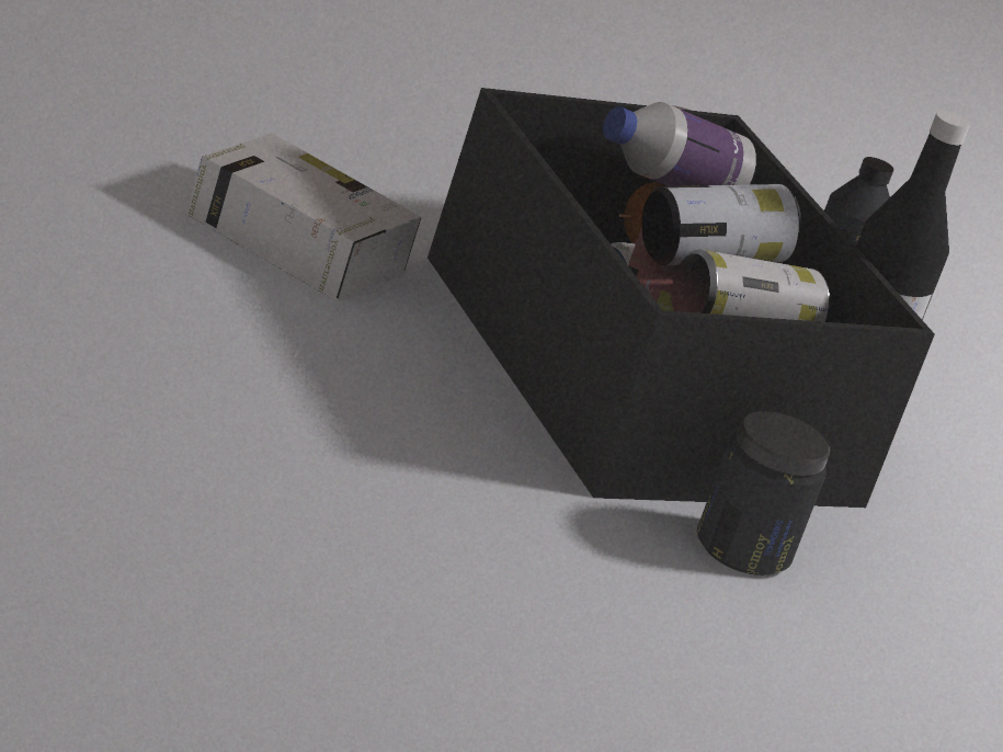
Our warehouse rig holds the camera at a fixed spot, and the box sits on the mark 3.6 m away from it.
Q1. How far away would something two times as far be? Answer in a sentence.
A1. Going by the figure you gave, it's 7.2 m.

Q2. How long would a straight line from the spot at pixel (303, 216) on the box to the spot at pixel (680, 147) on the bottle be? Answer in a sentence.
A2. The direct distance between the spot at pixel (303, 216) on the box and the spot at pixel (680, 147) on the bottle works out to 0.4 m.

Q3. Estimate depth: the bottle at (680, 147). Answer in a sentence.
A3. The camera is separated from the bottle at (680, 147) by 3.7 m.

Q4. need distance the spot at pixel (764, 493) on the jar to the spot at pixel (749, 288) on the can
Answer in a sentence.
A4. Measured in 3D, the distance from the spot at pixel (764, 493) on the jar to the spot at pixel (749, 288) on the can is 0.3 m.

